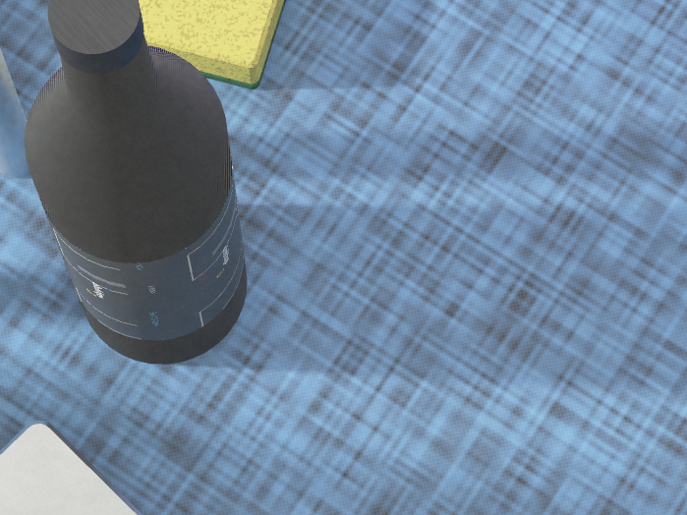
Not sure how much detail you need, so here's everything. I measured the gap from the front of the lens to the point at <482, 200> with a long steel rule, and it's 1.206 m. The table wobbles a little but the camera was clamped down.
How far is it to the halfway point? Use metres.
0.603 m.
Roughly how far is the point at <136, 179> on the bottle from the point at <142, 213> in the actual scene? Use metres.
About 0.022 m.
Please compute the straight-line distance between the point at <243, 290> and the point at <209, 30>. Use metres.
About 0.143 m.
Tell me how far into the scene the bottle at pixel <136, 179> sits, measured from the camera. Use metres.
About 0.944 m.
